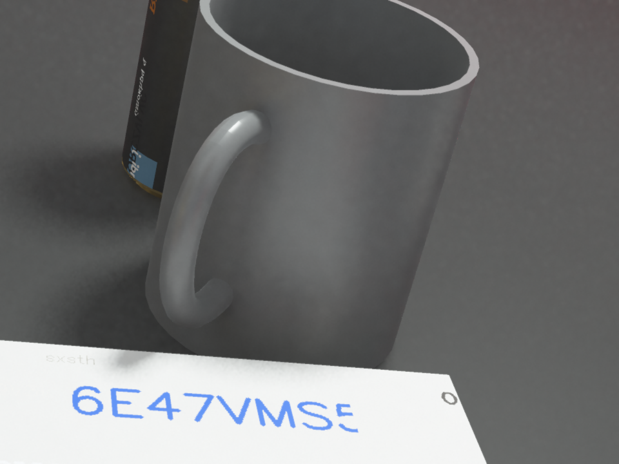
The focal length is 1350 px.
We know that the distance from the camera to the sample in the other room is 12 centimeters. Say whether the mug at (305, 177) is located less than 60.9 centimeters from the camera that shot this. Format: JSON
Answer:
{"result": true}
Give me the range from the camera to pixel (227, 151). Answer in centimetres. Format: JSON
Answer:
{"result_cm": 37.5}
